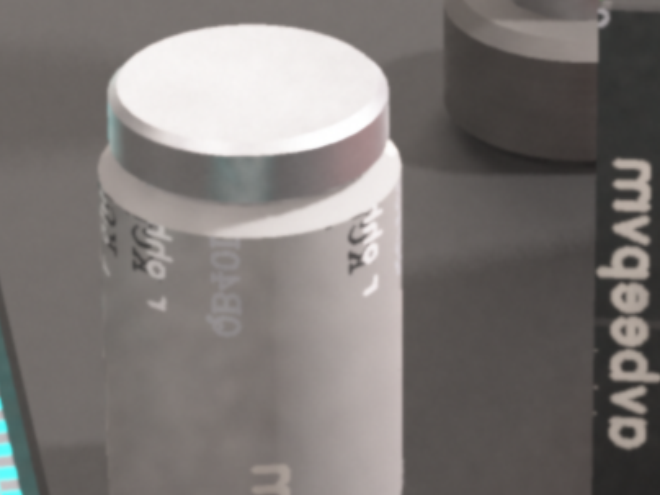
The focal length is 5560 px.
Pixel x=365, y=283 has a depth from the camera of 117.5 cm.
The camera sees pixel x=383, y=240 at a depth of 117.7 cm.
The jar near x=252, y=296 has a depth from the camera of 116.4 cm.
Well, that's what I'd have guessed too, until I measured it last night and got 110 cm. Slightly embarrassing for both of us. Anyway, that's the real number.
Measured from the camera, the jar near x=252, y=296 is 110 cm away.
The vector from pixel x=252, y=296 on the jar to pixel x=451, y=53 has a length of 21.2 cm.
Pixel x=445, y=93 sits 131.1 cm from the camera.
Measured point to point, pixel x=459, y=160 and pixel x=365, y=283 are 18.9 cm apart.
